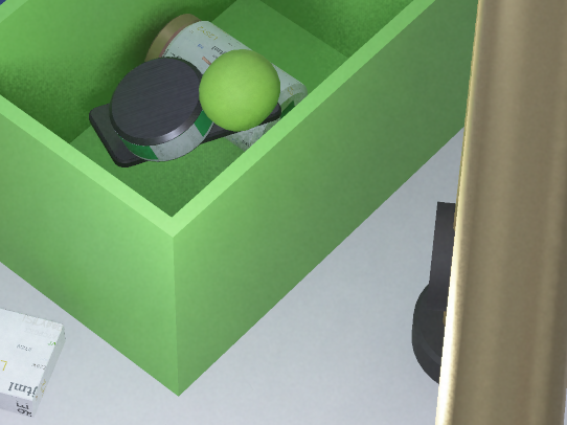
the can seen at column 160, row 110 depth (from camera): 207 centimeters
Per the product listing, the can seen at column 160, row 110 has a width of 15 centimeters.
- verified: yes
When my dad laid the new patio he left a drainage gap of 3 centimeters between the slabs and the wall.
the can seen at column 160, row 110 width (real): 15 centimeters
